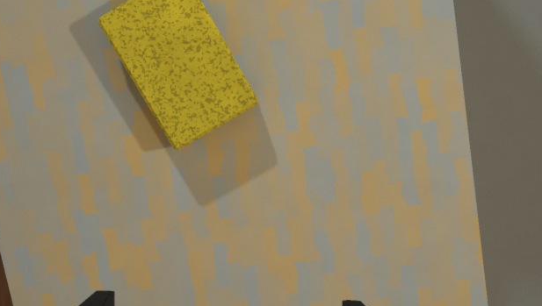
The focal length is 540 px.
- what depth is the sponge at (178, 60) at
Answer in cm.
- 33cm.
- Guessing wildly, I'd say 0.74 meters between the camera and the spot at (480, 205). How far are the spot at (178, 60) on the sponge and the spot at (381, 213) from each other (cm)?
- 17.4cm.
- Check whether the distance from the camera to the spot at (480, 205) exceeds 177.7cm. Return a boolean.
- False
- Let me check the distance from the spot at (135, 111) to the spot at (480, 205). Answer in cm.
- 110.4cm.
